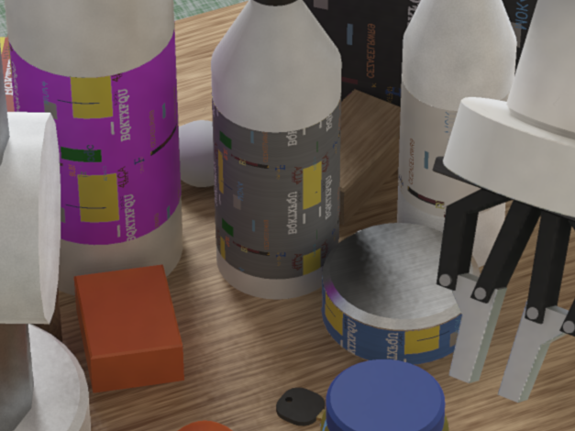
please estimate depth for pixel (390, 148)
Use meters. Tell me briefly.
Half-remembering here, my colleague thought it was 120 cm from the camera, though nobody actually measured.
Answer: Depth: 1.5 meters.
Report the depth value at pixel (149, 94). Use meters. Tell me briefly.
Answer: About 1.361 meters from the camera.
